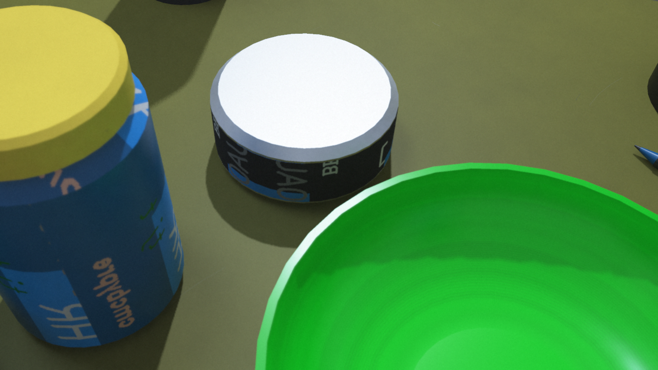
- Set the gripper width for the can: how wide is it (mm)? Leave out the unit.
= 80
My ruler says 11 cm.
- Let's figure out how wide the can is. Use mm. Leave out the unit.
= 110
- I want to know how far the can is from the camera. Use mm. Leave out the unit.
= 377
